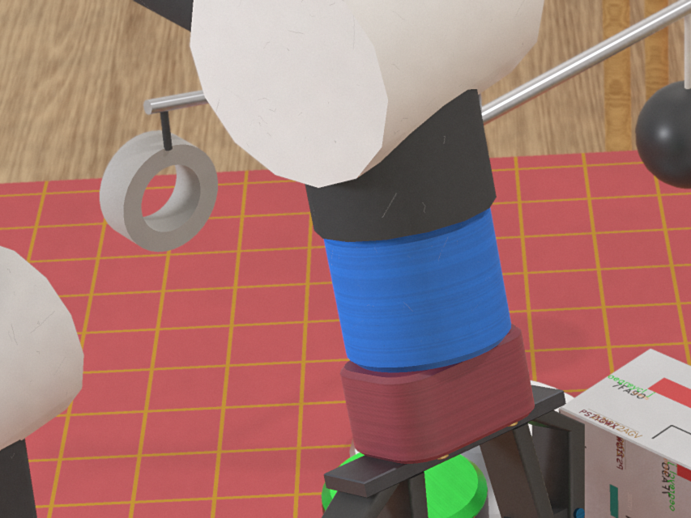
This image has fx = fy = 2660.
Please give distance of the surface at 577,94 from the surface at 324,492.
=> 2187 mm
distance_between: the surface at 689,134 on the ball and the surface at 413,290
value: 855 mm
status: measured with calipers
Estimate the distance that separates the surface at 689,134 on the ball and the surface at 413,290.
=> 855 mm
